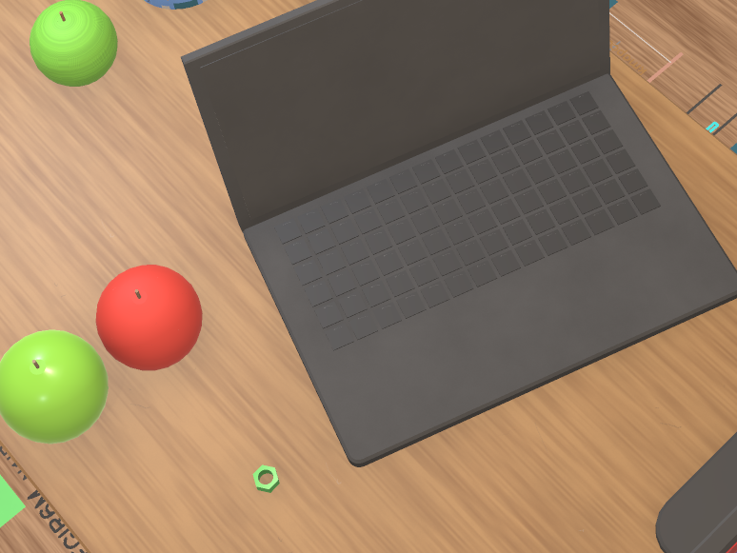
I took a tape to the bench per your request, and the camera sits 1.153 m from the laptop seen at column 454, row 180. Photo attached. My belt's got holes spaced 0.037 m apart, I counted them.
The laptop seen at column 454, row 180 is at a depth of 1.153 m.
